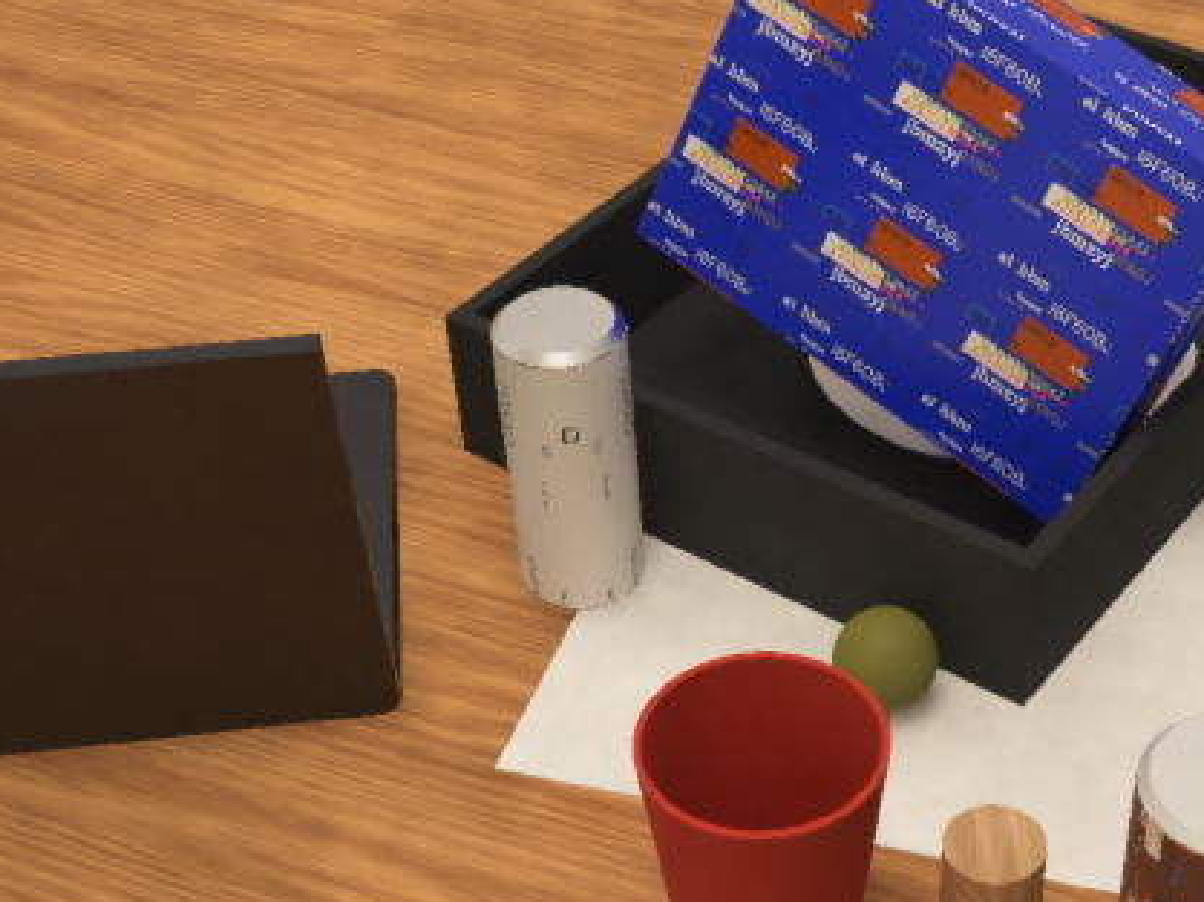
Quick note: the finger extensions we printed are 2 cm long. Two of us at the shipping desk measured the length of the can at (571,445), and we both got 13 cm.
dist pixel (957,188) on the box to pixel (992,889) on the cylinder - 28 cm
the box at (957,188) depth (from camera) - 86 cm
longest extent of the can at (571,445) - 13 cm
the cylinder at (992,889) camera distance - 74 cm
